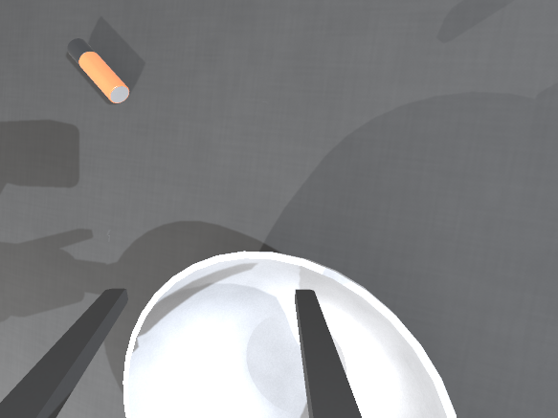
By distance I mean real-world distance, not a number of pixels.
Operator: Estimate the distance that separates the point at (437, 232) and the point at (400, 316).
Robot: About 1.9 inches.
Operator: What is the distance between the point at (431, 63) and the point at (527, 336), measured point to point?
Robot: About 5.4 inches.
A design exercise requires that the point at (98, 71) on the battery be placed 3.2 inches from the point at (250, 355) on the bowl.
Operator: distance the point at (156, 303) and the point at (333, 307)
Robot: About 3.5 inches.
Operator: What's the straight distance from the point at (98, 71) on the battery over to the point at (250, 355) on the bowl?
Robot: About 8 inches.
